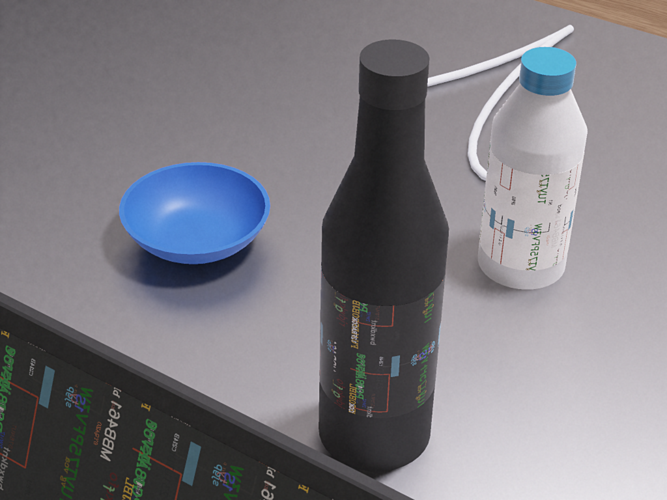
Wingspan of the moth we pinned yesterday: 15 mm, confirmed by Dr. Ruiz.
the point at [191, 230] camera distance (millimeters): 859
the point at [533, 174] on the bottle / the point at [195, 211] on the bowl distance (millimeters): 224
